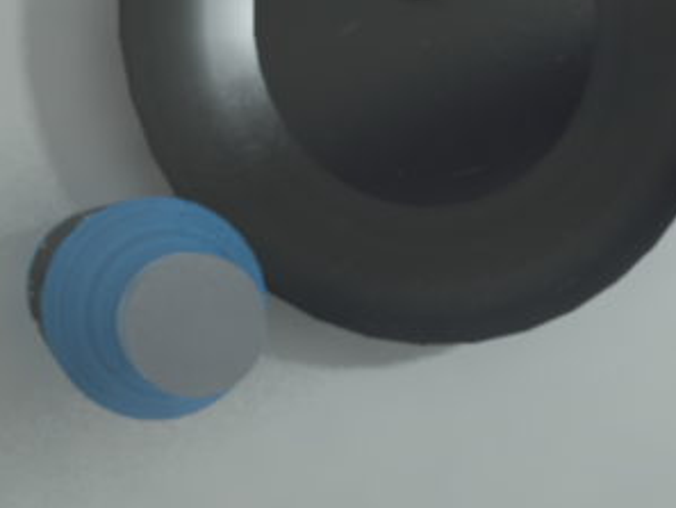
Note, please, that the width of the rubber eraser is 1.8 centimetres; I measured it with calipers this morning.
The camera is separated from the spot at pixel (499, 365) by 42.6 centimetres.
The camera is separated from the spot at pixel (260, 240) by 37.8 centimetres.
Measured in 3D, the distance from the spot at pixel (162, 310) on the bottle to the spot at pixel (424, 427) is 21.7 centimetres.
